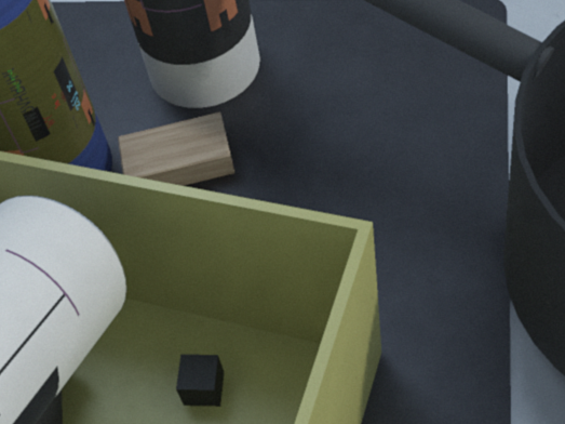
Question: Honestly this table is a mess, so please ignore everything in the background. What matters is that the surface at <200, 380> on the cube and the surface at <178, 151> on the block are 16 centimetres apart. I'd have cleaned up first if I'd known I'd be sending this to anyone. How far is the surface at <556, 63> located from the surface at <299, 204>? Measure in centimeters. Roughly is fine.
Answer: 17

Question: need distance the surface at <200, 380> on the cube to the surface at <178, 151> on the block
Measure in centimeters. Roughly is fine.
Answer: 16

